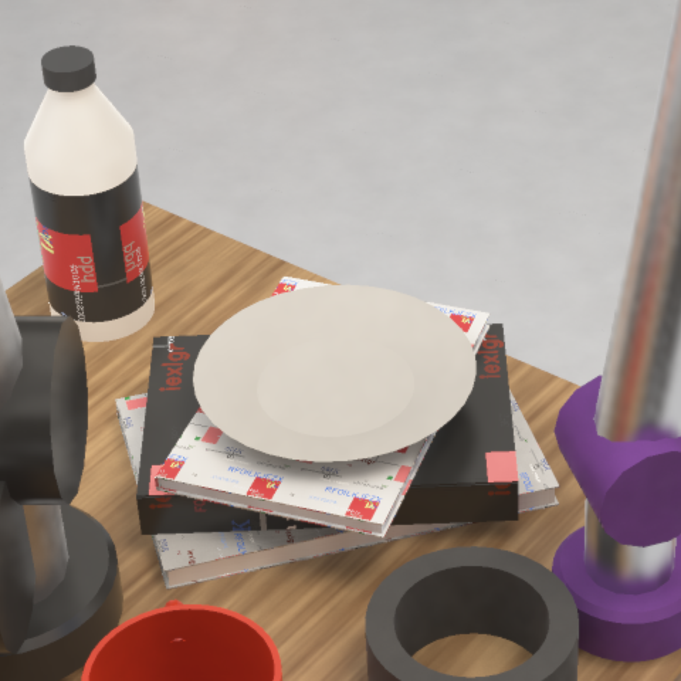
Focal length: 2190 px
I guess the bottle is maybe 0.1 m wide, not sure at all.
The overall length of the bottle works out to 0.19 m.
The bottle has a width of 0.06 m.
